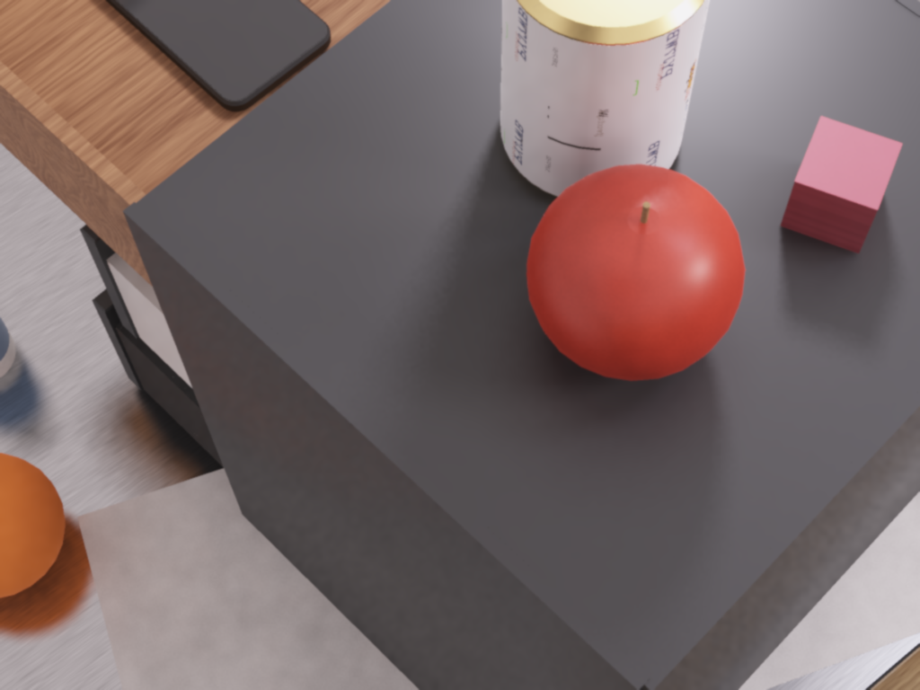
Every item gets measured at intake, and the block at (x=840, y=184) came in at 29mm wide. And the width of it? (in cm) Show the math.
True size: about 2.9 cm, as given
No estimate is needed, so the answer is 2.9 cm.
